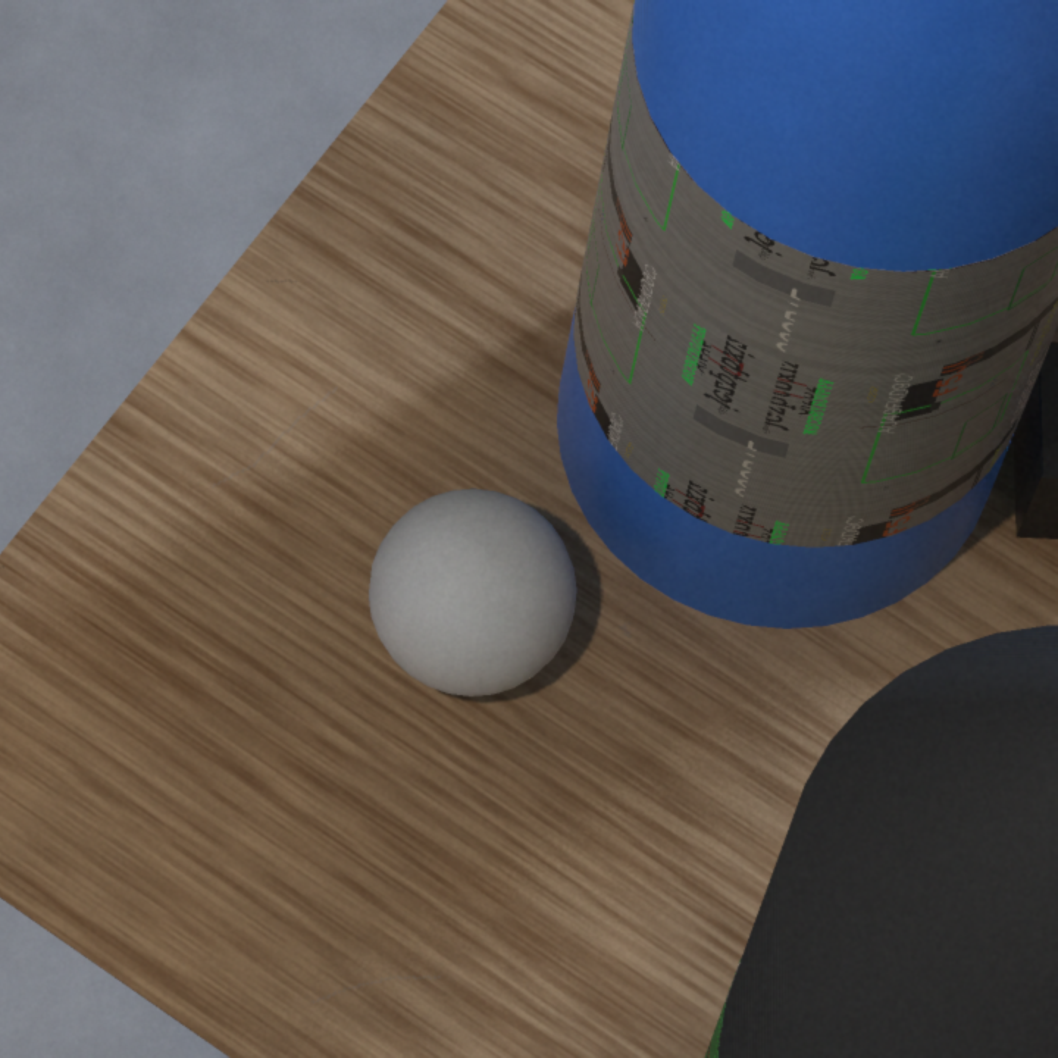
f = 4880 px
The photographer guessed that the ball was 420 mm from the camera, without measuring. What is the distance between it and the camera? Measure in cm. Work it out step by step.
True size: about 3.9 cm
Opposite edges: (370, 579), (573, 605)
Size in pixels = sqrt((573 - 370)^2 + (605 - 579)^2) = 205 px
Distance = focal length * true size / size in pixels = 4880 * 3.9 / 205 = 92.8 cm
